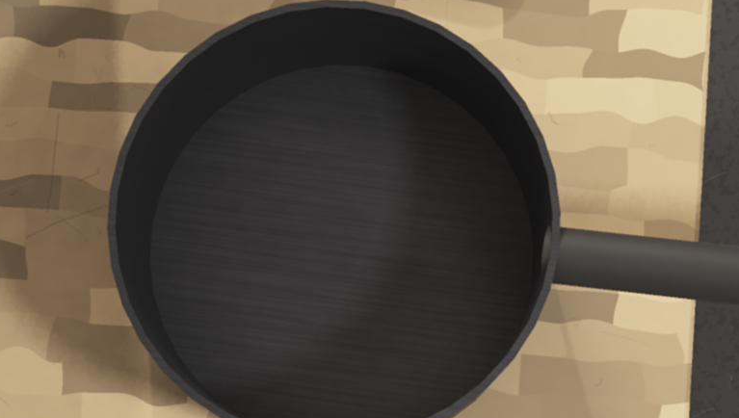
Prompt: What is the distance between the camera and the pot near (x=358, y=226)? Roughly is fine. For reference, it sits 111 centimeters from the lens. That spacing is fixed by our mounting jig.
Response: The answer is 111 centimeters.

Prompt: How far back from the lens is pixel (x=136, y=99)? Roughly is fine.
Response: 113 centimeters from the camera.

